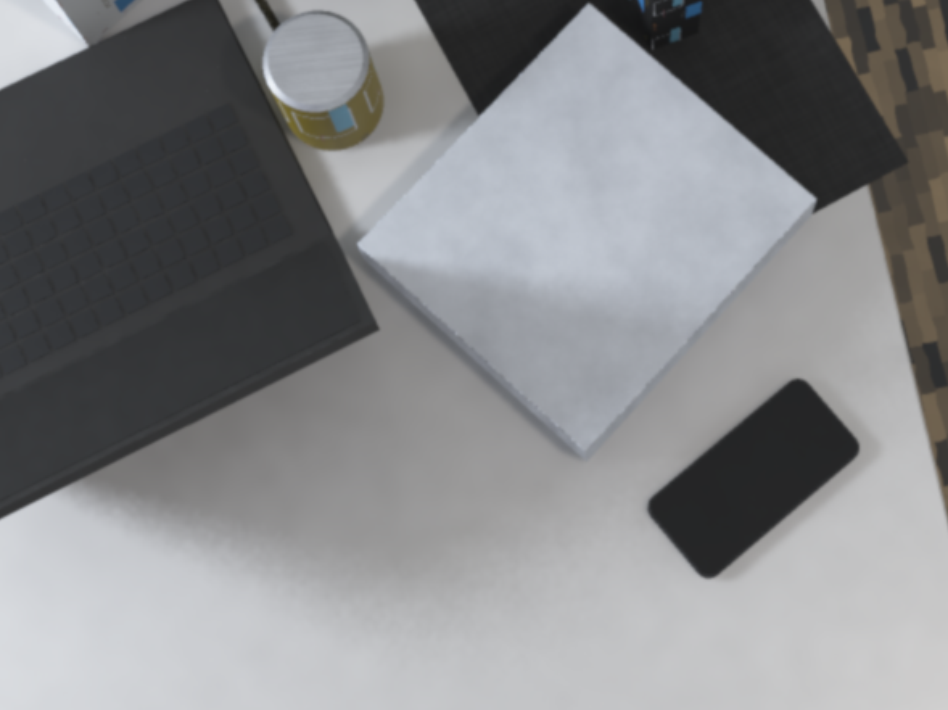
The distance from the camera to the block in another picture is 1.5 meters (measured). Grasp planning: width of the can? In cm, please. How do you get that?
Distance from the camera ≈ 156.0 cm
Edge pixels: (276, 98), (373, 63)
Apparent span = √((373 − 276)² + (98 − 63)²) = 103 px
Focal length ≈ 2250 px
Physical span = distance from the camera × apparent span / focal length = 156.0 × 103 / 2250 = 7.1 cm
